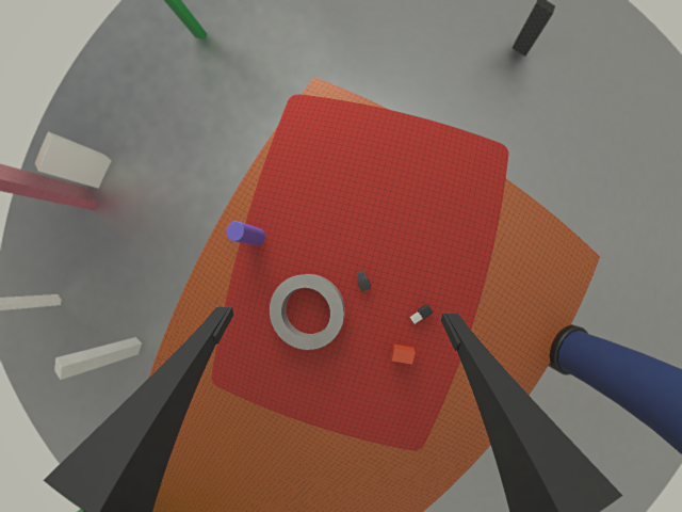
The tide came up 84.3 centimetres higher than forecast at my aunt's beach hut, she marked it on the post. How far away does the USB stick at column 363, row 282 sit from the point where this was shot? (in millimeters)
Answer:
424
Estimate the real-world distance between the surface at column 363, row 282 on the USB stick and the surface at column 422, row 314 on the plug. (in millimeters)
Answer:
101
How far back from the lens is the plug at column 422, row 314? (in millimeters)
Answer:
409
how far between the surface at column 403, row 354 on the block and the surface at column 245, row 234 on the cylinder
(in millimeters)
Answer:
286
